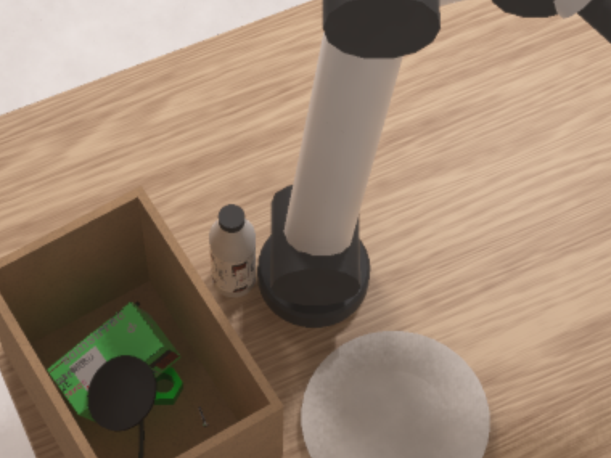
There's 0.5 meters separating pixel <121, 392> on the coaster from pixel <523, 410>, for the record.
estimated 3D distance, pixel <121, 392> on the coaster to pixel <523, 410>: 0.5 meters
